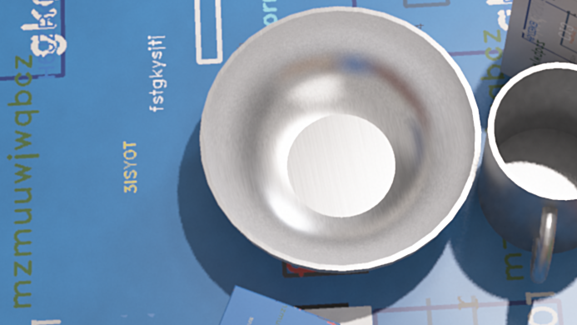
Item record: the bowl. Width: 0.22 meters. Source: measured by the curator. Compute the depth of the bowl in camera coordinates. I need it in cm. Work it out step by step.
Real span = 22.0 cm (your figure)
Edge pixels: (200, 140), (480, 140)
Span in pixels = 480 - 200 = 280 px
Focal length ≈ 2040 px
Distance = focal length * real span / span in pixels = 2040 * 22.0 / 280 = 160.3 cm
